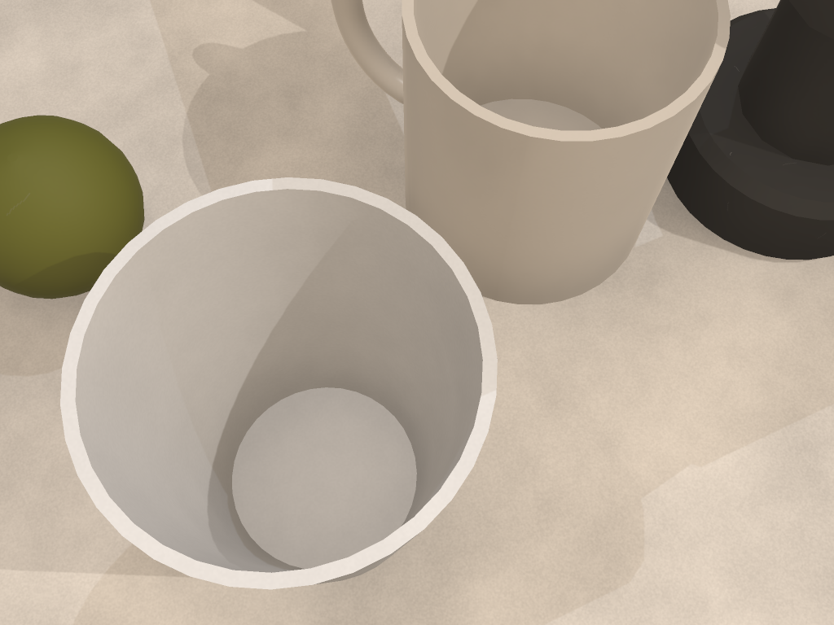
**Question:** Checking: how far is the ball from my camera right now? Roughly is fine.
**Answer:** 26 centimeters.

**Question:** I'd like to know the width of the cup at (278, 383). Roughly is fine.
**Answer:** 9 centimeters.

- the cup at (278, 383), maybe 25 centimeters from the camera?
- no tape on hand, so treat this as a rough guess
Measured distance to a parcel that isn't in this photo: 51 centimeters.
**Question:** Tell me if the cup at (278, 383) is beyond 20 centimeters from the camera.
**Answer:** Yes.

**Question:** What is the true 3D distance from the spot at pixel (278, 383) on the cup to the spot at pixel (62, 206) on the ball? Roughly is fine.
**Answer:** 8 centimeters.

